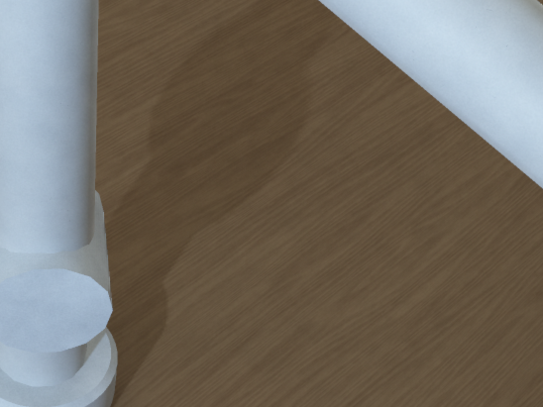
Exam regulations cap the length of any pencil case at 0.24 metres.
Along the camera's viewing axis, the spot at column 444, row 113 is 1.01 metres out.
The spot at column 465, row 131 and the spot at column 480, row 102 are 0.54 metres apart.
